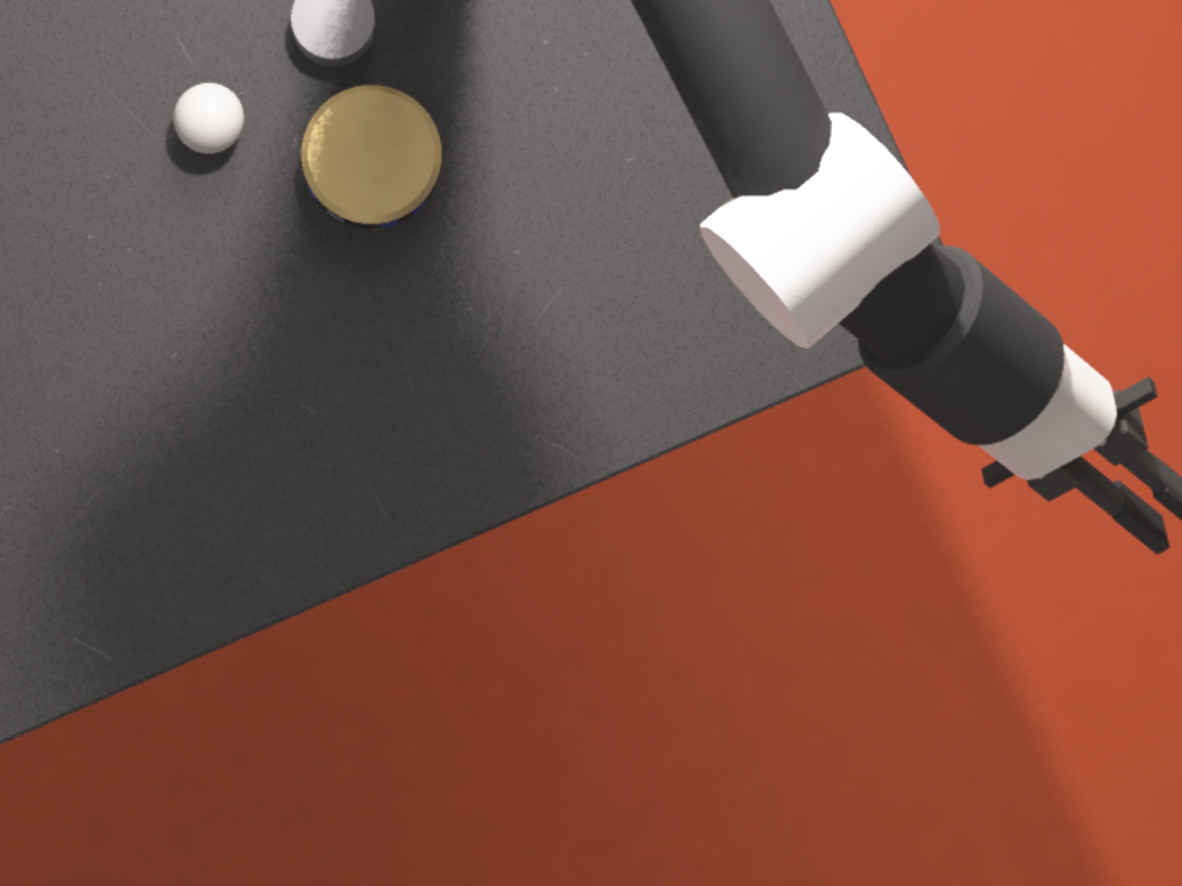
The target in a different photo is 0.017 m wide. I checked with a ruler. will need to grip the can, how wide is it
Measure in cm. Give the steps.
Depth ~ 184.2 cm
Edges: (303, 156), (440, 156)
Size in pixels = 440 - 303 = 137 px
Focal length ~ 3050 px
True size = depth * size in pixels / focal length = 184.2 * 137 / 3050 = 8.3 cm
